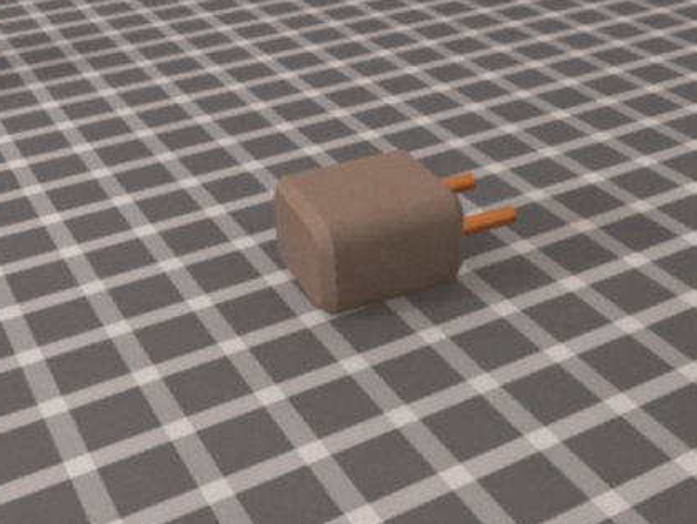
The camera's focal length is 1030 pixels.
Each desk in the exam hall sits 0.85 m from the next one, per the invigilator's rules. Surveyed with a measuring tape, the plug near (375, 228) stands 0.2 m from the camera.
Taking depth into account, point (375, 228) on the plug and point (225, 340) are 0.037 m apart.
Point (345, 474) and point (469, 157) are 0.12 m apart.
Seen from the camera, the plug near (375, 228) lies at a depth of 0.2 m.
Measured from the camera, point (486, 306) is 0.211 m away.
